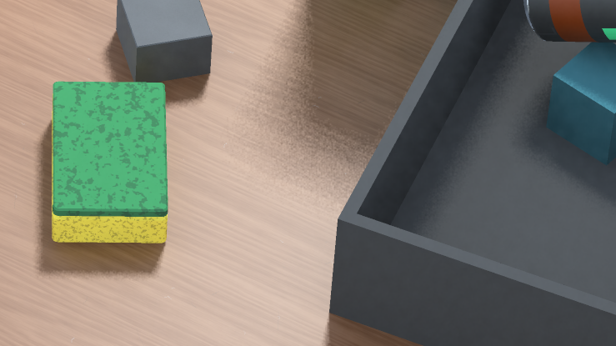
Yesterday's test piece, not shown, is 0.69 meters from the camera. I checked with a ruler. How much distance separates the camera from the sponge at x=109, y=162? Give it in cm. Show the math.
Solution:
Real size ≈ 6.1 cm
Edges: (52, 162), (166, 162)
Apparent size = 166 - 52 = 114 px
Focal length ≈ 4450 px
Depth = focal length × real size / apparent size = 4450 × 6.1 / 114 = 238.1 cm
